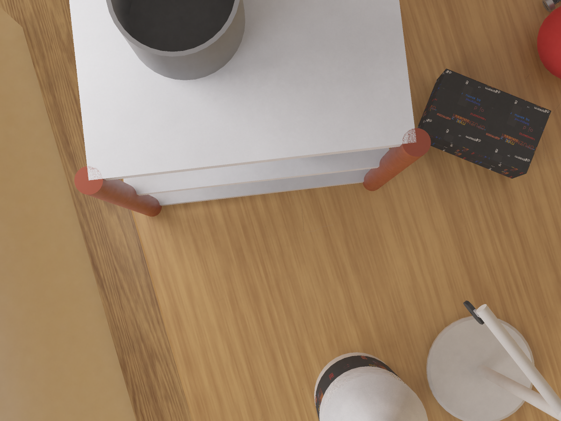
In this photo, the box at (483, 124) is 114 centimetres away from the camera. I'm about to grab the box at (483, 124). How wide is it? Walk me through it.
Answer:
Depth = 114.0 cm (given)
Endpoints: (427, 102), (537, 146)
Size in the image = √((537 − 427)² + (146 − 102)²) = 118 px
Focal length ≈ 1120 px
Physical size = depth × size in the image ÷ focal length = 114.0 × 118 ÷ 1120 = 12.0 cm
